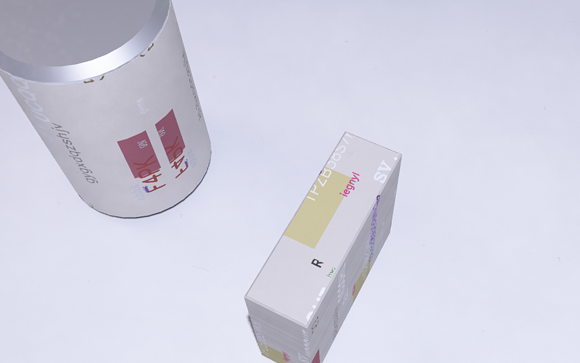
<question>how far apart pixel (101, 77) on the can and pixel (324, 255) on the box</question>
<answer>10.5 cm</answer>
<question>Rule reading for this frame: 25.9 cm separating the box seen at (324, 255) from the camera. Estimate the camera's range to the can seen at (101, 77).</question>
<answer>26.5 cm</answer>
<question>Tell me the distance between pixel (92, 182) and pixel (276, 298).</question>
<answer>12.7 cm</answer>
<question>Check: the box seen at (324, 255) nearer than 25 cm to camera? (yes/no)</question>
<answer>no</answer>
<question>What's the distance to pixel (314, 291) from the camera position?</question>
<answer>25.2 cm</answer>
